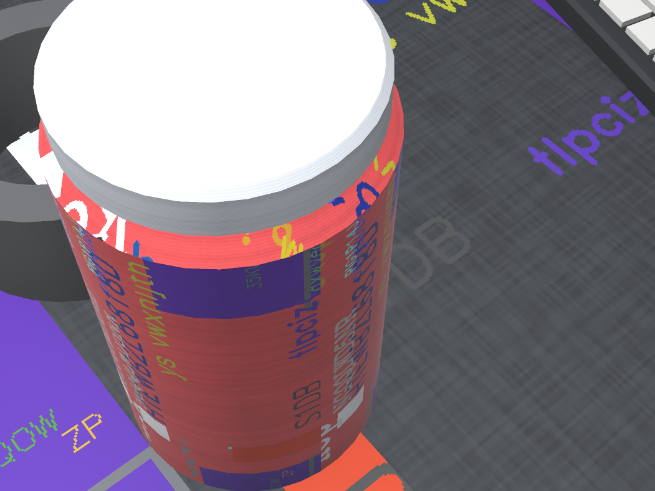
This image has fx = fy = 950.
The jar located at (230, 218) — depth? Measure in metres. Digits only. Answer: 0.186
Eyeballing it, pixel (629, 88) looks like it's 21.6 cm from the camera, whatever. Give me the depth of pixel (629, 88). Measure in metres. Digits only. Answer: 0.402
